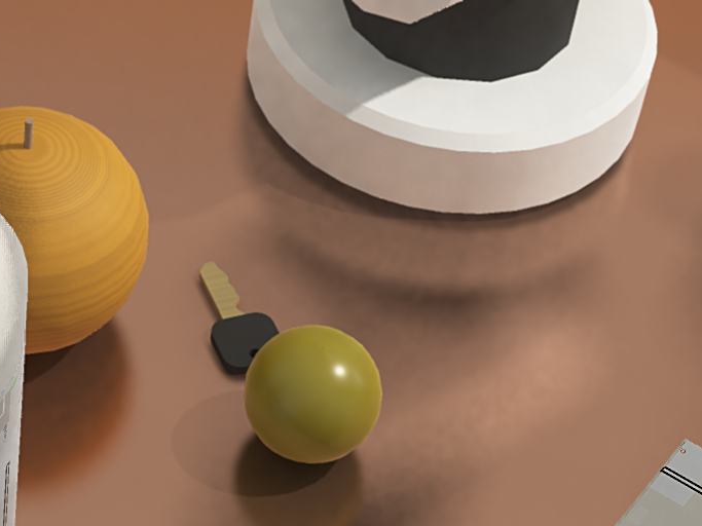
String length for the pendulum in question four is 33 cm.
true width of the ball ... 4 cm
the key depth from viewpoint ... 82 cm
